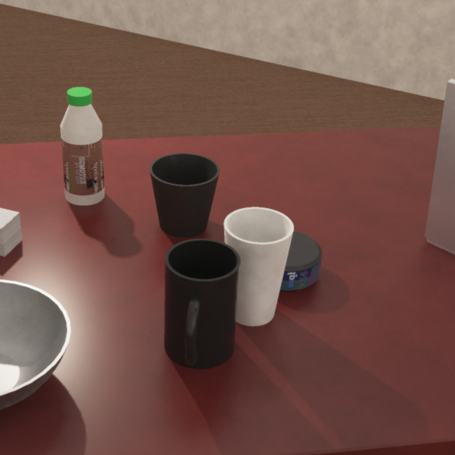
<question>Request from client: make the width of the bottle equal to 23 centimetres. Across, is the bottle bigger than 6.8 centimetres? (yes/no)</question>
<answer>No</answer>
